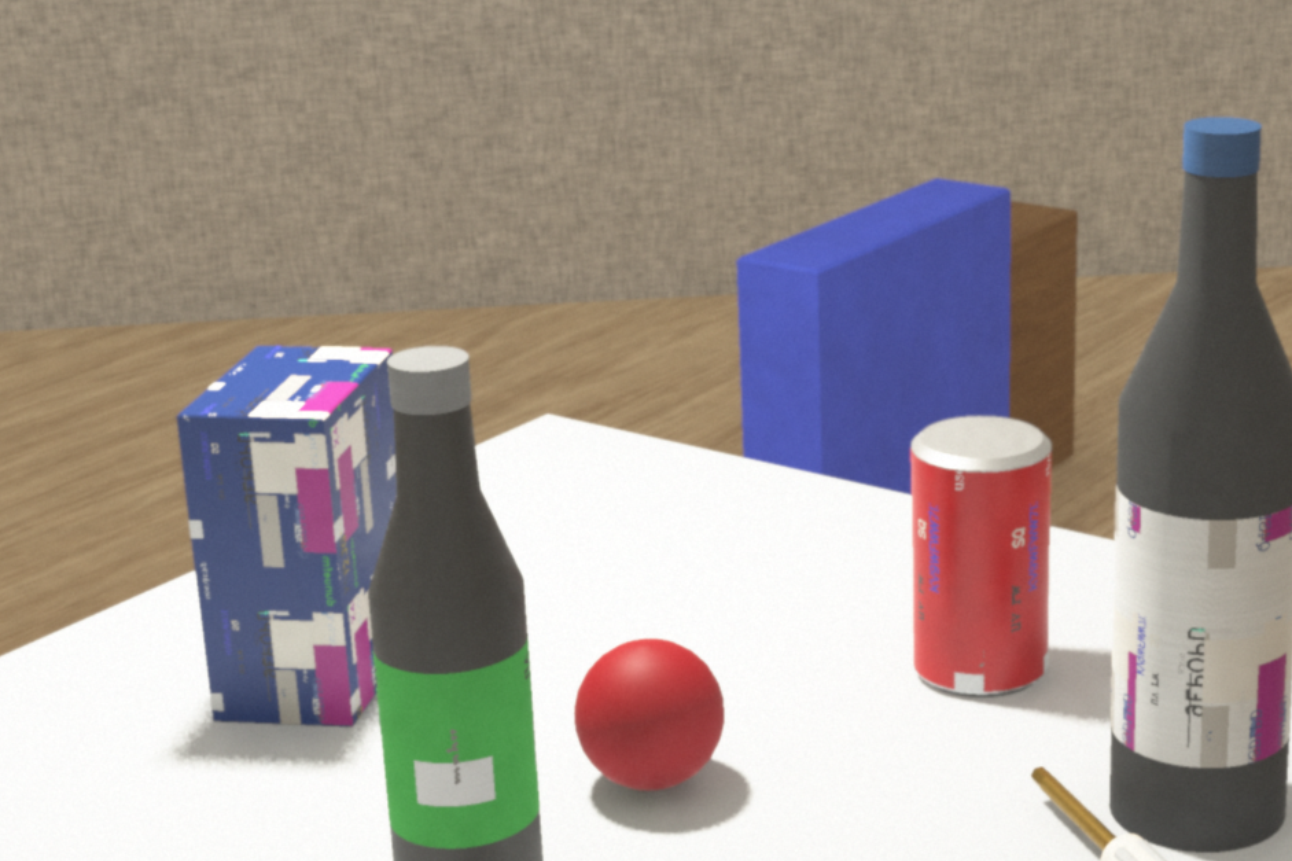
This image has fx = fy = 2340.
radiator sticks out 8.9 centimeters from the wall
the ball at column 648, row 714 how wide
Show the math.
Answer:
Depth ≈ 101.4 cm
Endpoints: (574, 714), (724, 714)
Span in the image = 724 - 574 = 150 px
Real span = depth · span in the image / focal length = 101.4 · 150 / 2340 = 6.5 cm
